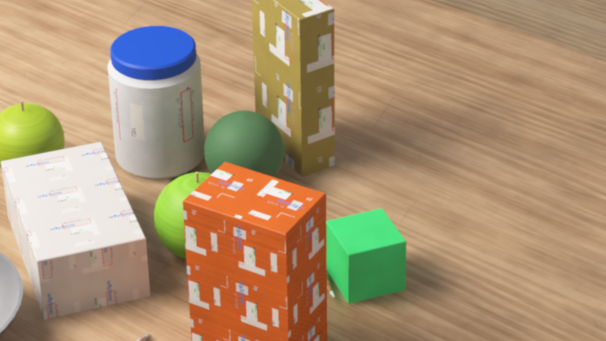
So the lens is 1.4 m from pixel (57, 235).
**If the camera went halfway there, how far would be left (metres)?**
0.7 m

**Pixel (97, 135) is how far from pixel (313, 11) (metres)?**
~0.27 m

